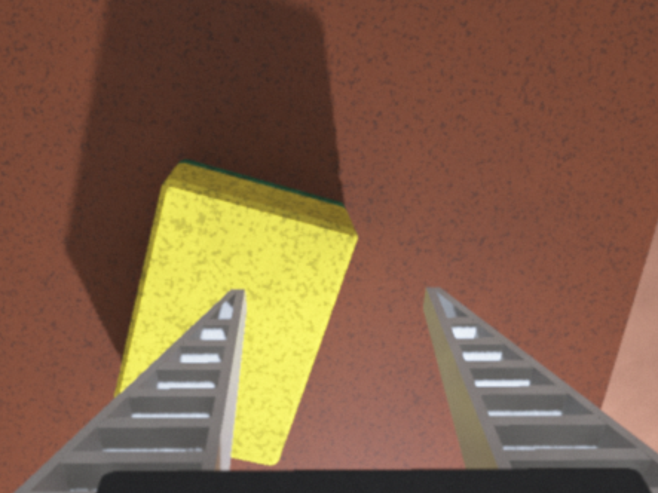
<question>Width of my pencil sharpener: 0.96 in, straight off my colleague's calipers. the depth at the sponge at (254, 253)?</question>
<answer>About 7.1 in</answer>
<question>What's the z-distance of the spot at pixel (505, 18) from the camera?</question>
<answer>About 7.6 in</answer>
